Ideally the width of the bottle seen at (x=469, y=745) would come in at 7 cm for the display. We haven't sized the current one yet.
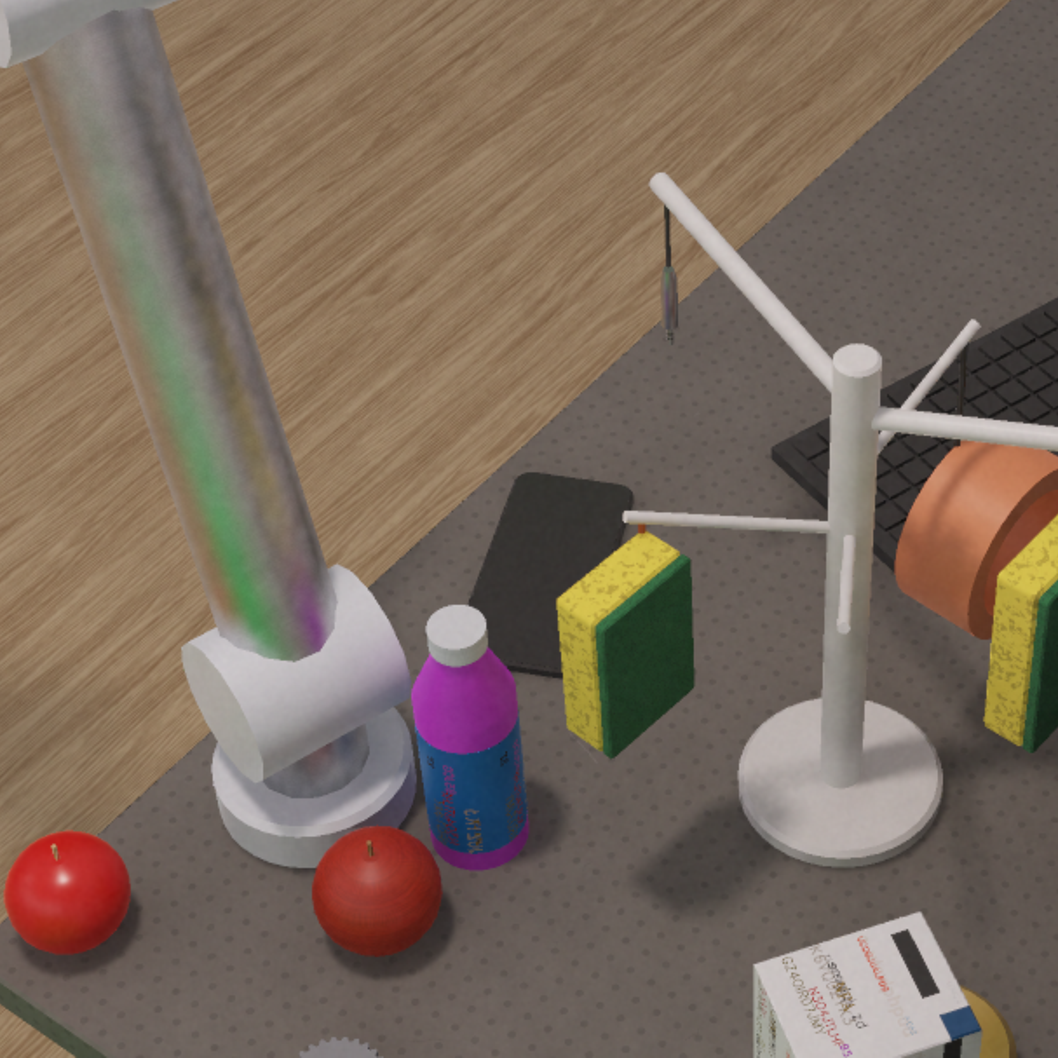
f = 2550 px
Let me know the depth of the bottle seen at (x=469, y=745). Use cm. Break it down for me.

True size ≈ 5.2 cm
Endpoints: (419, 743), (519, 731)
Apparent size = √((519 − 419)² + (743 − 731)²) = 101 px
Distance from the camera = focal length × true size ÷ apparent size = 2550 × 5.2 ÷ 101 = 131.3 cm
